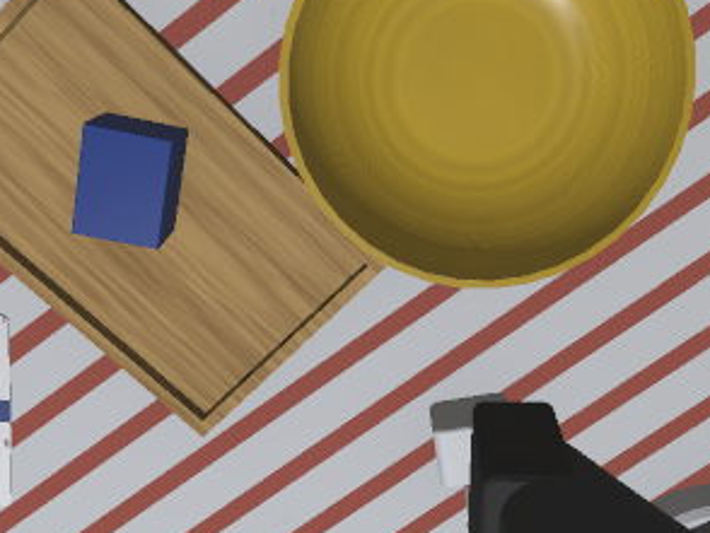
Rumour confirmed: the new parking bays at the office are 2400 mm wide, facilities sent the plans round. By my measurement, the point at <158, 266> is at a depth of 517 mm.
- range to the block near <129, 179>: 461 mm
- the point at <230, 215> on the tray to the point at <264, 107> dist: 61 mm
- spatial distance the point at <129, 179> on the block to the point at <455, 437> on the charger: 215 mm
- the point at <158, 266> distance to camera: 517 mm
